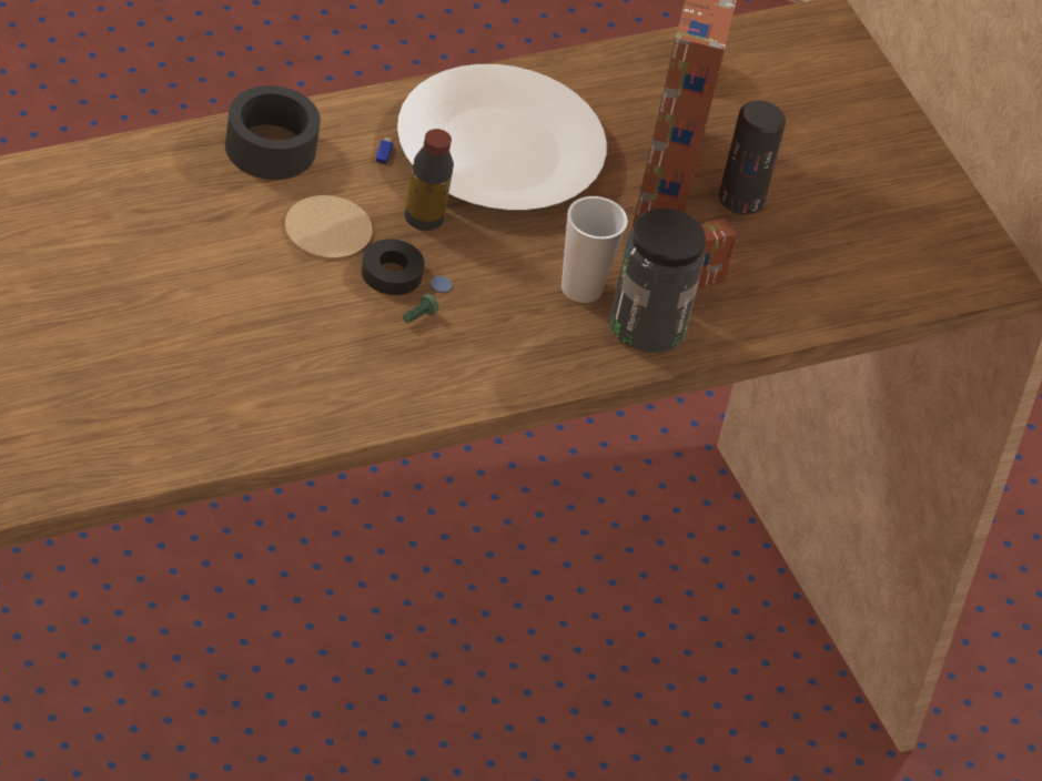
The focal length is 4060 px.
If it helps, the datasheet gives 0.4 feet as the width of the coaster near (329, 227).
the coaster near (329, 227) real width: 0.4 feet
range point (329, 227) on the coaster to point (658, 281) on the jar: 1.6 feet
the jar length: 0.7 feet
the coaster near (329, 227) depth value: 18.9 feet
